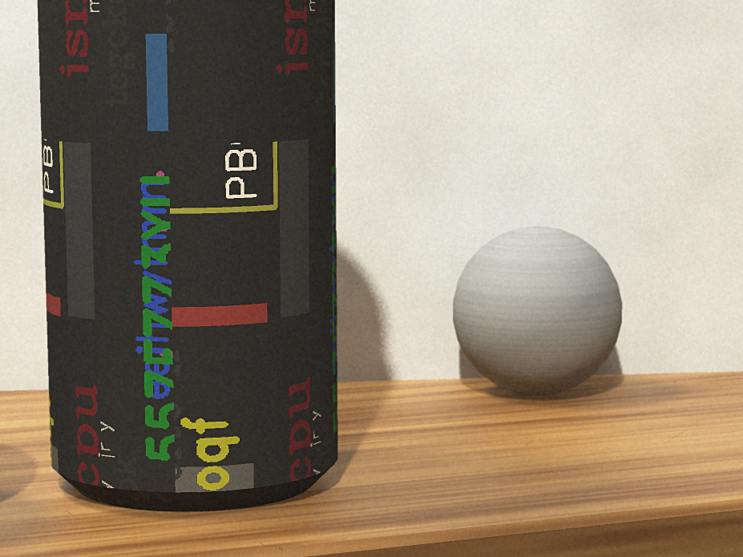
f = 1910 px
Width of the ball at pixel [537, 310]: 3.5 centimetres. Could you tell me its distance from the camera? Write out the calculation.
True size ~ 3.5 cm, as given
Opposite edges: (453, 310), (621, 310)
Apparent size = 621 - 453 = 168 px
Distance = focal length * true size / apparent size = 1910 * 3.5 / 168 = 39.8 cm
